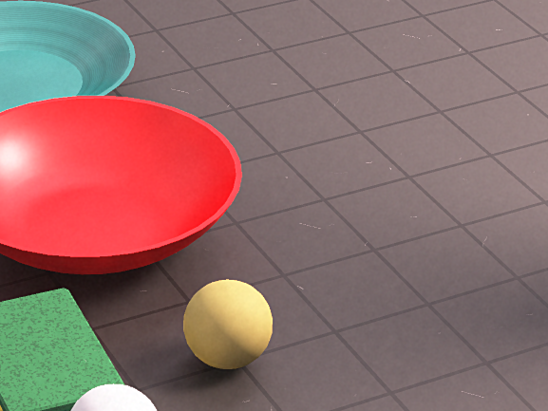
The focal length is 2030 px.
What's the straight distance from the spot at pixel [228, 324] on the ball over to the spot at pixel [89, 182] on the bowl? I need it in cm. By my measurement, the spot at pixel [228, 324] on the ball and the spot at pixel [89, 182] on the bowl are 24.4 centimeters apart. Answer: 24.4 centimeters
